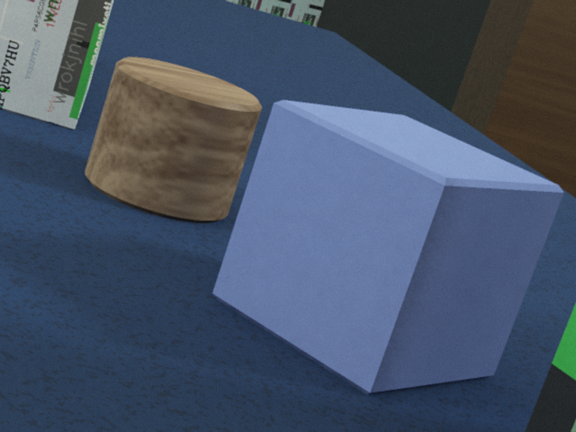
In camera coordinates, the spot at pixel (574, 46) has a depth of 2391 millimetres.
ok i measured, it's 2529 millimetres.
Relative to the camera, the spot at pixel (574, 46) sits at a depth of 2529 millimetres.
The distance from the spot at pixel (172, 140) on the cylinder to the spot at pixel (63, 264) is 70 millimetres.
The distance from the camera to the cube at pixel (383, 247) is 299 millimetres.
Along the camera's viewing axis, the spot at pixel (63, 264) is 322 millimetres out.
